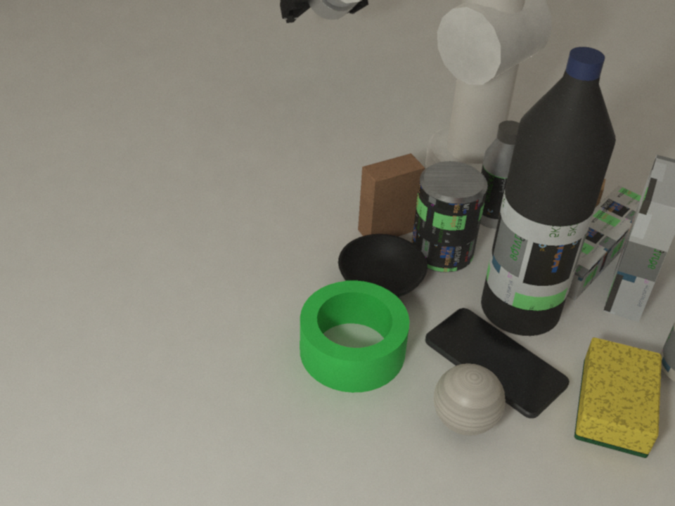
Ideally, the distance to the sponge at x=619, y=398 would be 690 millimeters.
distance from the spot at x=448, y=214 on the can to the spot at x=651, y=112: 503 millimeters
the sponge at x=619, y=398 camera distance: 789 millimeters
